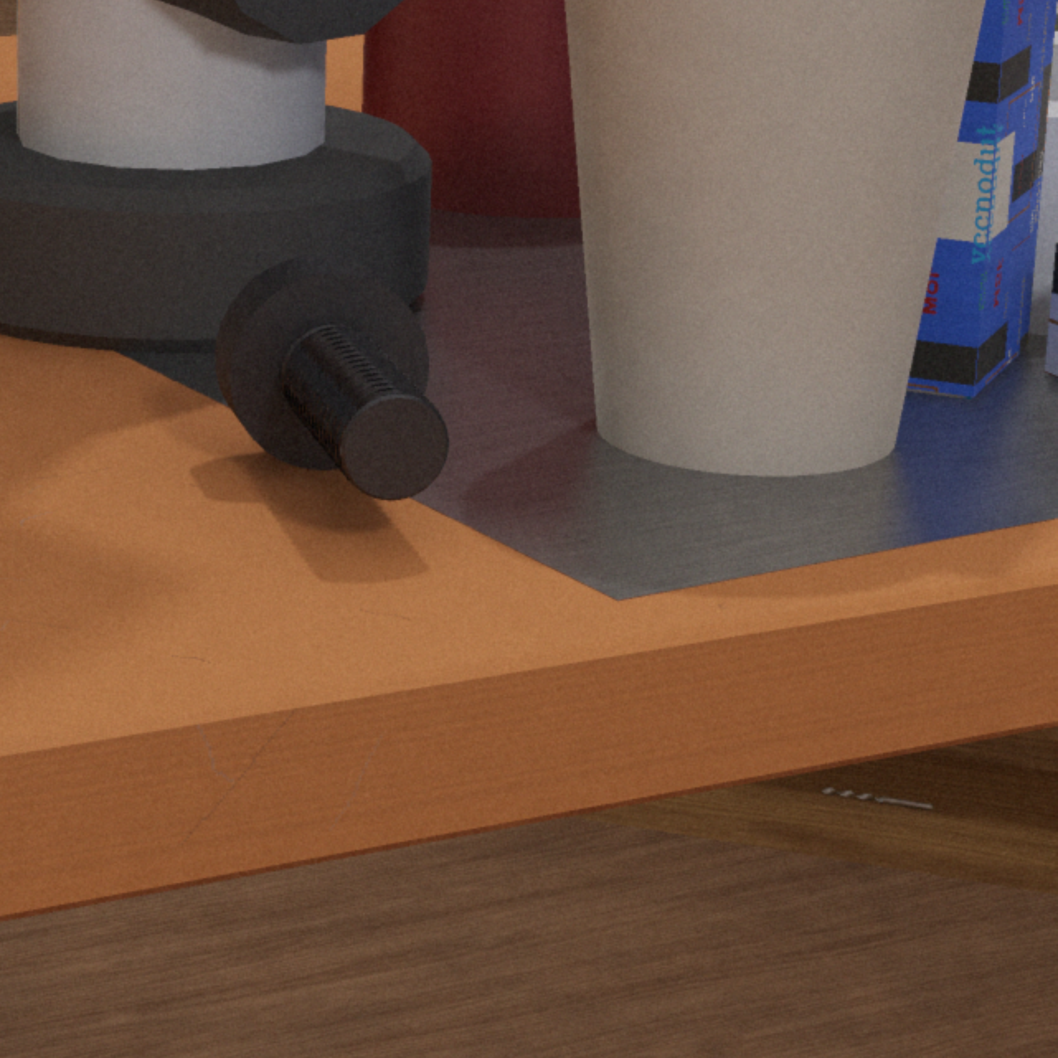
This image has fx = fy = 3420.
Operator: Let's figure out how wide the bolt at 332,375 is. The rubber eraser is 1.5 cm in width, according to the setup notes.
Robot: ~3.7 cm
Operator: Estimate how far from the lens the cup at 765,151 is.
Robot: ~61.7 cm
